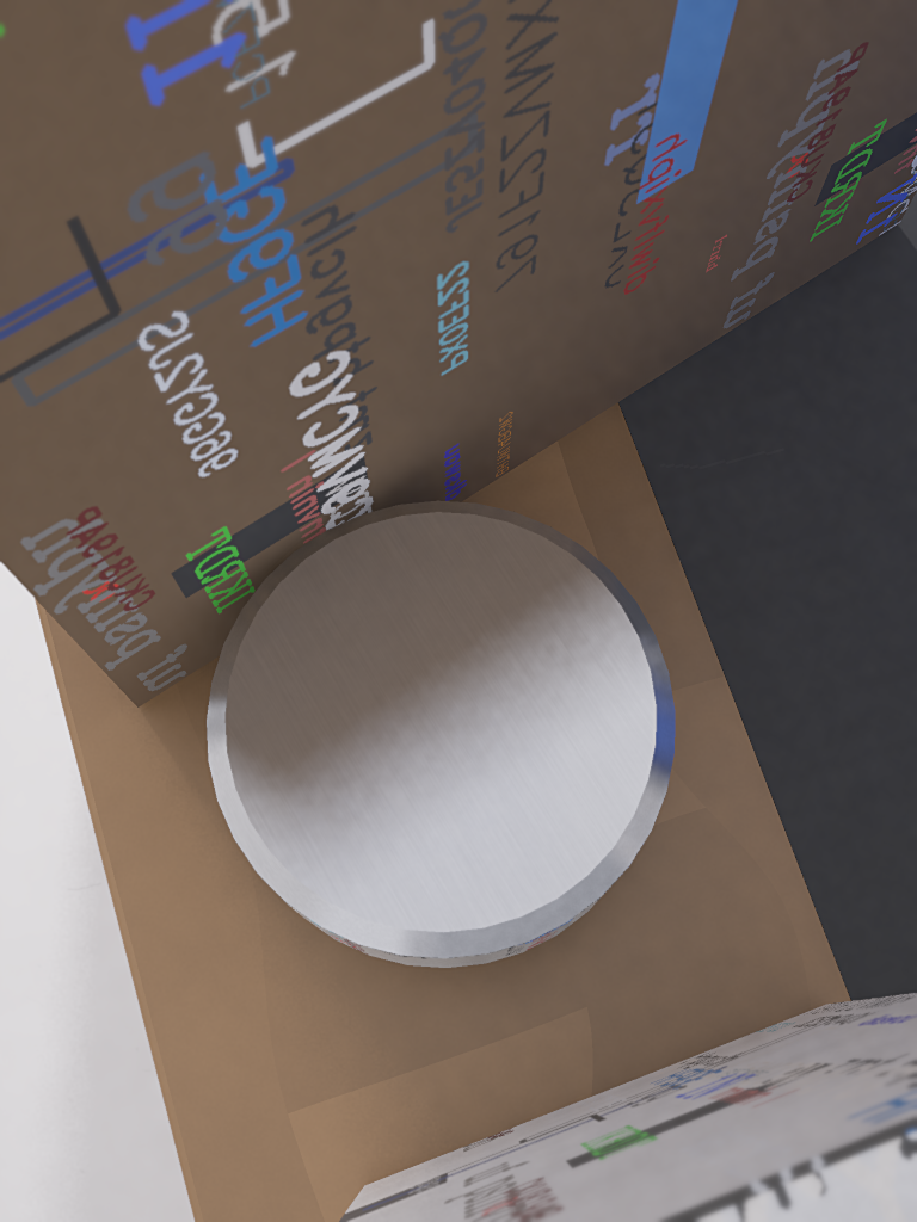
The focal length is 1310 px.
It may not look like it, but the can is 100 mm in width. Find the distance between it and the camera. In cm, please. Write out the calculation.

Actual size ≈ 10.0 cm (from the question)
Edges: (269, 574), (611, 885)
Size in the image = √((611 − 269)² + (885 − 574)²) = 462 px
Distance = focal length × actual size ÷ size in the image = 1310 × 10.0 ÷ 462 = 28.4 cm
